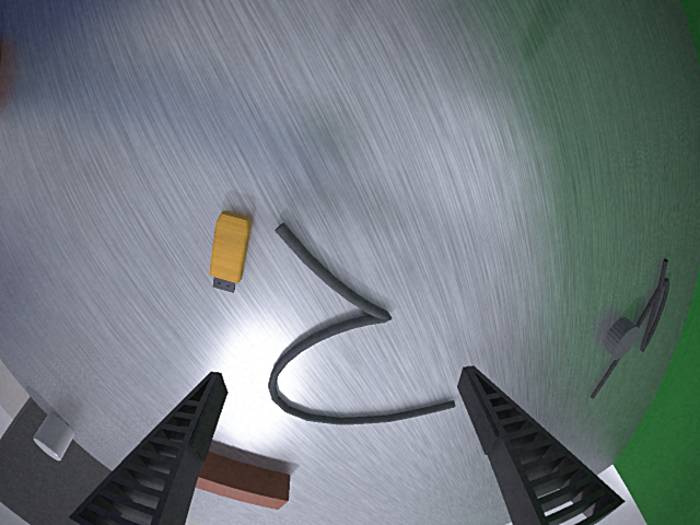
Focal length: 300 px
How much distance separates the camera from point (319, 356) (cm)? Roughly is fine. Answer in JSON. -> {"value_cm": 21}
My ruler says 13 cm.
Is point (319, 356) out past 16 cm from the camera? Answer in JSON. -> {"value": false}
